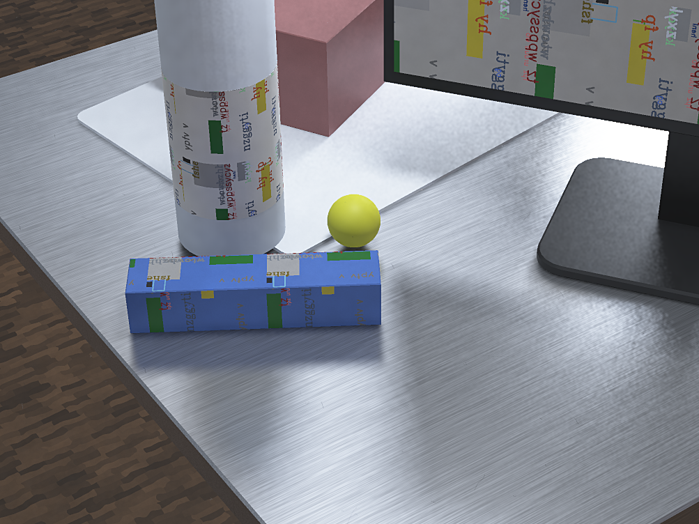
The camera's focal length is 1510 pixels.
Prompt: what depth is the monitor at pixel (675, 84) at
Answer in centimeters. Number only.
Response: 114.3

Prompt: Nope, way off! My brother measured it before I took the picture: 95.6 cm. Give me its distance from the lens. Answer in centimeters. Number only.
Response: 95.6

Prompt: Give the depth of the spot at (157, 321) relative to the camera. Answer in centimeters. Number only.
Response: 94.5

